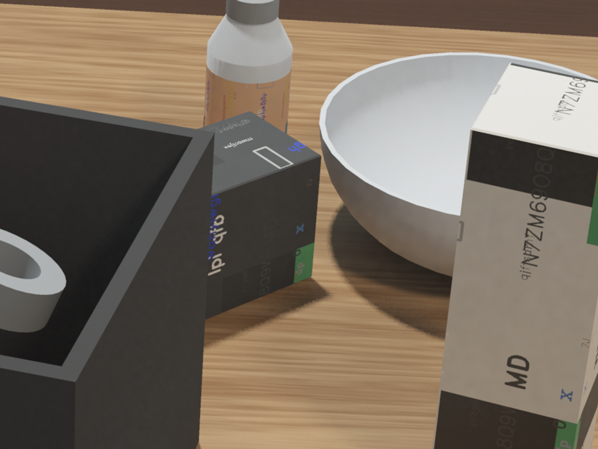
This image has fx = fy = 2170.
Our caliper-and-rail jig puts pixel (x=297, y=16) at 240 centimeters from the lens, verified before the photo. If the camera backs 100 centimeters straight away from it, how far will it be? 340 centimeters
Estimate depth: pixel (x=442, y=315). roughly 96.3 centimeters
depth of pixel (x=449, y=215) roughly 92.6 centimeters
